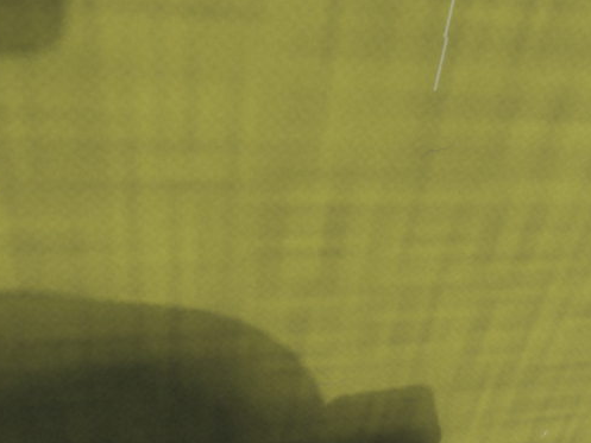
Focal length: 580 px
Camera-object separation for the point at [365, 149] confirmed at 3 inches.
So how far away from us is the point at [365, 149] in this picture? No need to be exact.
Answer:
3 inches
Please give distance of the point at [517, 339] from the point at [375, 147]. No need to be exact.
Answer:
about 2 inches
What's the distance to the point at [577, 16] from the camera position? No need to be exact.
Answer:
about 3 inches
